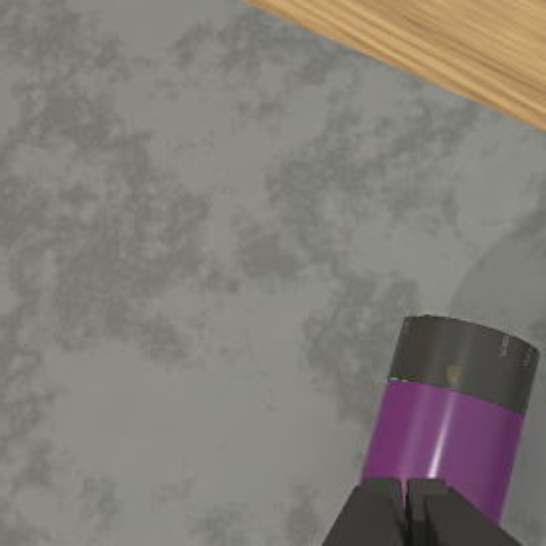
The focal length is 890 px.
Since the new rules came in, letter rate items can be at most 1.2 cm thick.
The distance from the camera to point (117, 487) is 23.5 cm.
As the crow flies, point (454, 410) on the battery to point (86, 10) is 17.3 cm.
